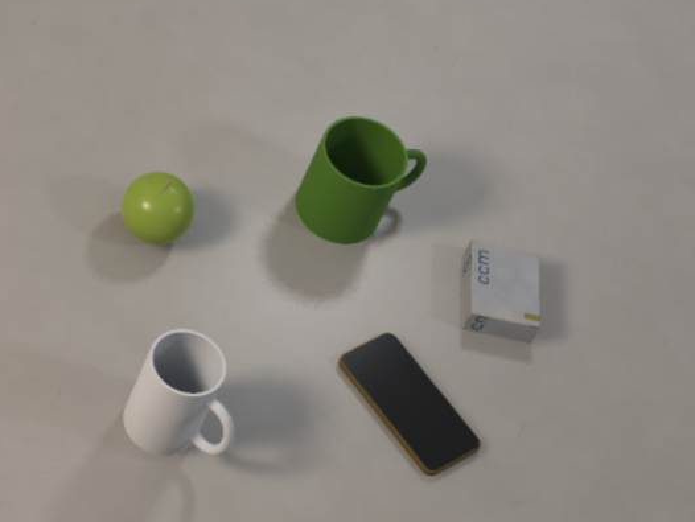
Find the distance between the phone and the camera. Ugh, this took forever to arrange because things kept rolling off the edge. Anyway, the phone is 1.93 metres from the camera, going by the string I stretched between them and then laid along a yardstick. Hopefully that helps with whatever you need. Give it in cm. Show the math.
Depth = 193.0 cm (as stated)
There's nothing to calculate: the depth is 193.0 cm.
